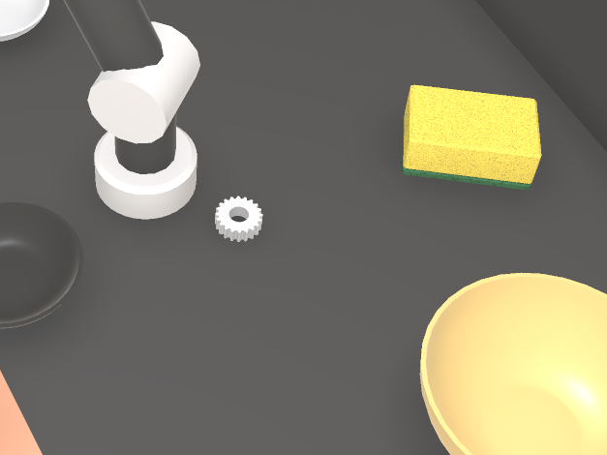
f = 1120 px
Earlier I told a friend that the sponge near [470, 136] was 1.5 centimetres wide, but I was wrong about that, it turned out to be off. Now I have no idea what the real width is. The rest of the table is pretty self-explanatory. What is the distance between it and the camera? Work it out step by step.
True size ~ 6.9 cm
Edge pixels: (466, 182), (477, 92)
Size in the image = sqrt((477 - 466)**2 + (182 - 92)**2) = 91 px
Depth = focal length * true size / size in the image = 1120 * 6.9 / 91 = 84.9 cm
